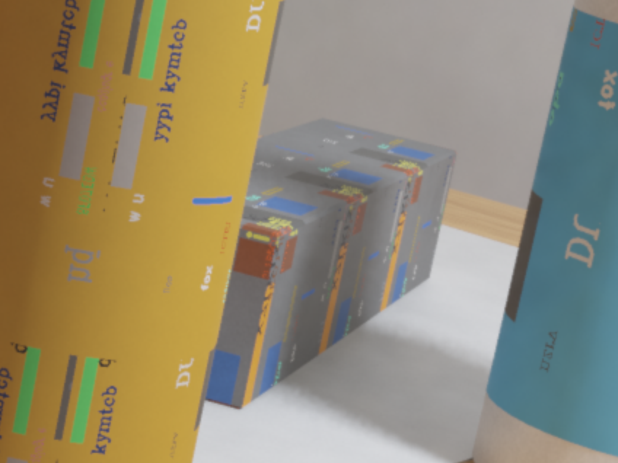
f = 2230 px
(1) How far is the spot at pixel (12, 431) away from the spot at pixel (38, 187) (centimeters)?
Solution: 4.1 centimeters
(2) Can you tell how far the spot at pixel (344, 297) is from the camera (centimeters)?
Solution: 56 centimeters
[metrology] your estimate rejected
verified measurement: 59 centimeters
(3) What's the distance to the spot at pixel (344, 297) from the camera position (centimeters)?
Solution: 59 centimeters
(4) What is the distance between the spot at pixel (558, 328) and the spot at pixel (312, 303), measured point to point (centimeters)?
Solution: 8.9 centimeters
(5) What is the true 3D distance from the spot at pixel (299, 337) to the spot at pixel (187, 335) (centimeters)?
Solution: 15.6 centimeters
